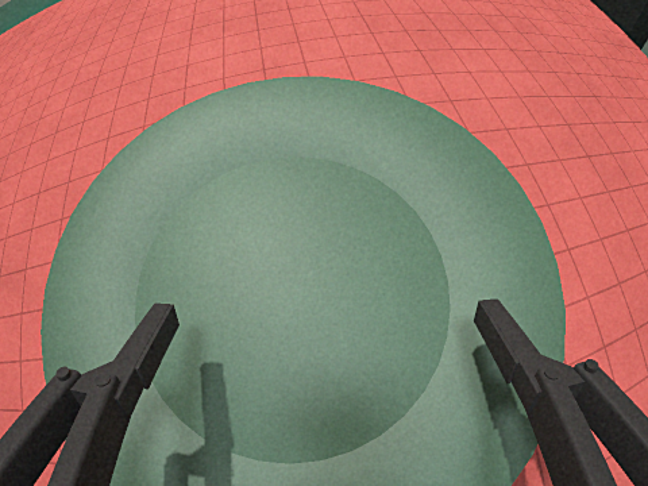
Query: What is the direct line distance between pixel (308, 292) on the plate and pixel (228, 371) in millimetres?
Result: Approx. 48 mm
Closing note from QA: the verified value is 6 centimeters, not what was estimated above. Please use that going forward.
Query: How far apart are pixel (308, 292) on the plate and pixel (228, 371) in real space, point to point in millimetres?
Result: 60 mm
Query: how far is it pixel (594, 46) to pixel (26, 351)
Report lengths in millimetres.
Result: Approx. 640 mm
